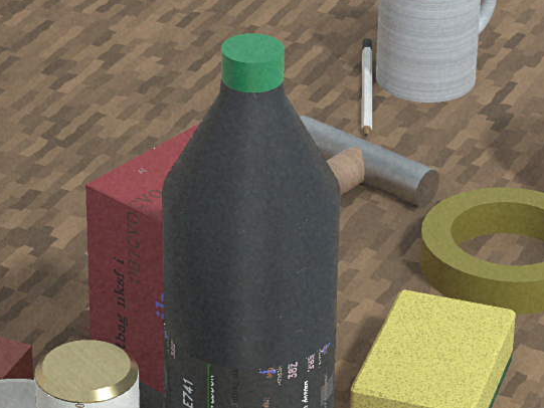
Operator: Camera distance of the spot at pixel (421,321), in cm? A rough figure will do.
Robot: Around 148 cm.
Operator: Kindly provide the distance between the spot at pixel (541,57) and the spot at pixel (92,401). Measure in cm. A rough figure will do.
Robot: Around 69 cm.
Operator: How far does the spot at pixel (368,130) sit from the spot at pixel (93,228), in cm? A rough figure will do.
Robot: Around 40 cm.
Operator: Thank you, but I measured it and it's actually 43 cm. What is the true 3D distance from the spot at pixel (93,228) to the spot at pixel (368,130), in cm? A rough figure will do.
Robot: 43 cm.
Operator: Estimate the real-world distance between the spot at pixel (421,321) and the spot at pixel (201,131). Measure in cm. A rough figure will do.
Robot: Around 34 cm.
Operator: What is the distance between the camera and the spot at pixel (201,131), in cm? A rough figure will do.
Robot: Around 128 cm.
